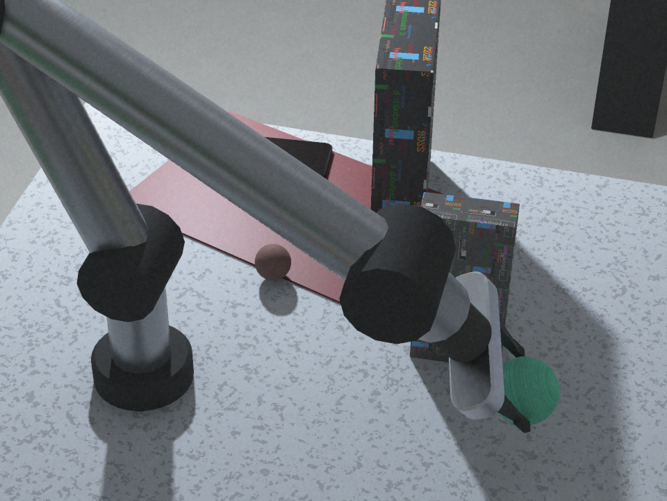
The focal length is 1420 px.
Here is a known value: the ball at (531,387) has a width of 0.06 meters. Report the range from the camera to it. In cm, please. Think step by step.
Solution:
Real size = 6.0 cm (given)
Endpoints: (509, 360), (553, 411)
Size in pixels = sqrt((553 - 509)**2 + (411 - 360)**2) = 67 px
Depth = focal length * real size / size in pixels = 1420 * 6.0 / 67 = 127.2 cm
